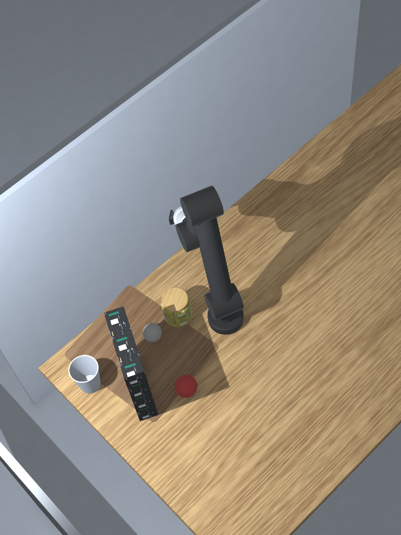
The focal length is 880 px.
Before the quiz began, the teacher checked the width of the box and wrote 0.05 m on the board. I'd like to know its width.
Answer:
0.05 m
